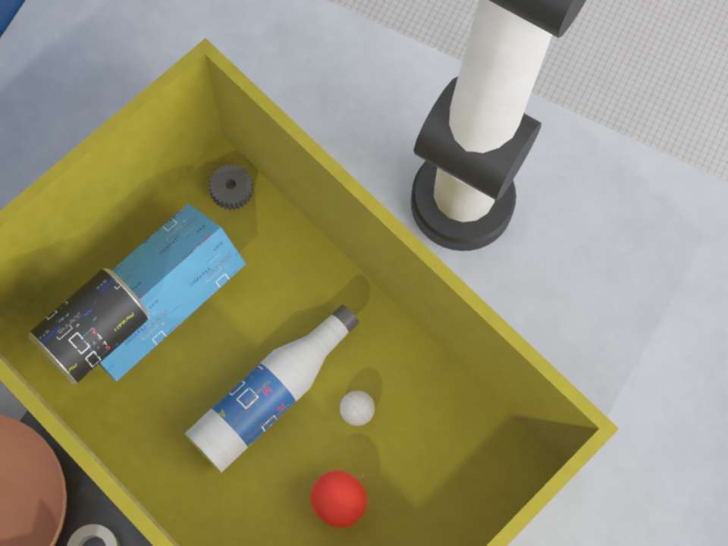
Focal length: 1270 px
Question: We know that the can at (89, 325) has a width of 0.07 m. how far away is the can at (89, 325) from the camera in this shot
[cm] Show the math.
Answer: Real size = 7.0 cm (as stated)
Opposite edges: (67, 299), (112, 351)
Size in the image = sqrt((112 - 67)**2 + (351 - 299)**2) = 69 px
Depth = focal length * real size / size in the image = 1270 * 7.0 / 69 = 128.8 cm
